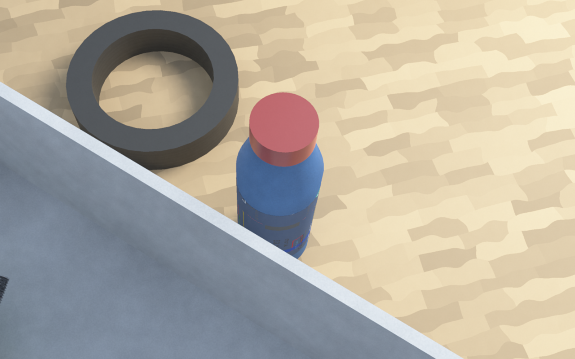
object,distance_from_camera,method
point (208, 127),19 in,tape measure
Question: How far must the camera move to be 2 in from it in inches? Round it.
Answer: 17 in.

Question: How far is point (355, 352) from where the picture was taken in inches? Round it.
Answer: About 15 in.

